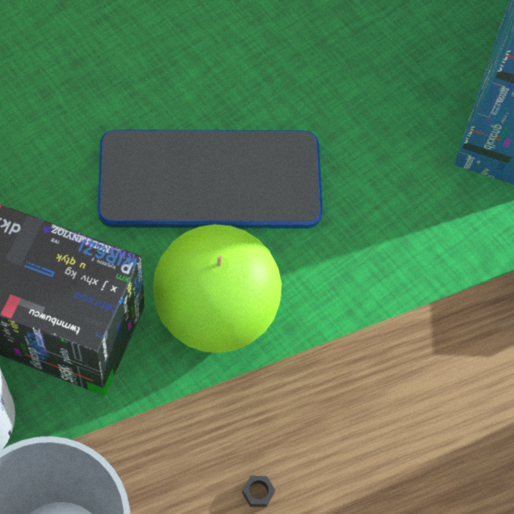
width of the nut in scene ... 16 millimeters
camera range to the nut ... 637 millimeters
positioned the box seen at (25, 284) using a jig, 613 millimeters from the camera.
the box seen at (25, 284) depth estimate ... 613 millimeters
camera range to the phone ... 717 millimeters
